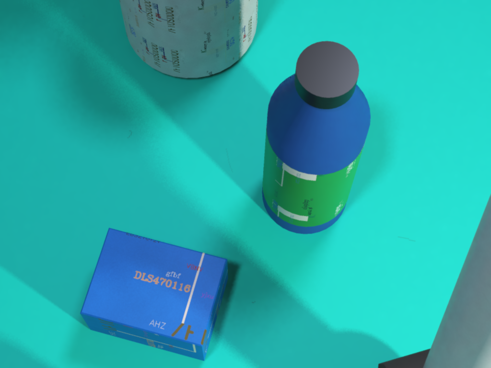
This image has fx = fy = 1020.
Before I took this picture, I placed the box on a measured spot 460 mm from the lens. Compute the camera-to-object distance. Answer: That's given as 460 mm.
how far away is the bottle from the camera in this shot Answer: The camera is 408 mm from the bottle.
